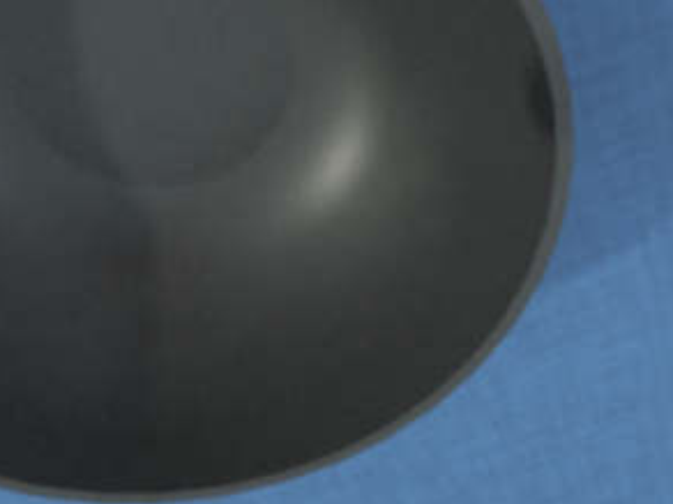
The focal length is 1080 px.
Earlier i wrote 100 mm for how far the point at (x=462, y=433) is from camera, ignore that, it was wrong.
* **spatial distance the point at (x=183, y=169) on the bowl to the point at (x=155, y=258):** 21 mm
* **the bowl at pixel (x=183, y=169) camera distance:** 230 mm
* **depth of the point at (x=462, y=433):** 296 mm
